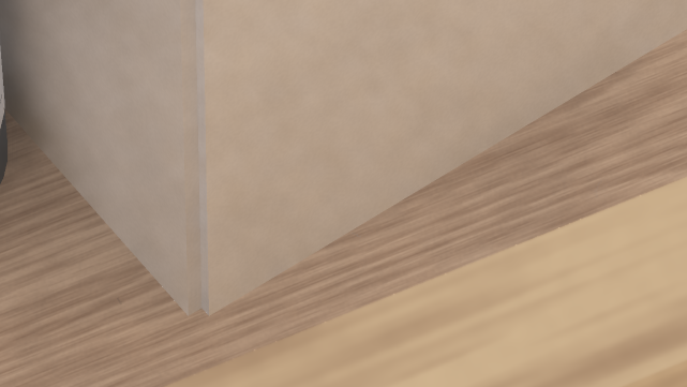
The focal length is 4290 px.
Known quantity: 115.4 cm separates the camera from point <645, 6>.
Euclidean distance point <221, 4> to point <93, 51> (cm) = 6.9
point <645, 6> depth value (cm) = 115.4
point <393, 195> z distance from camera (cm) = 113.7
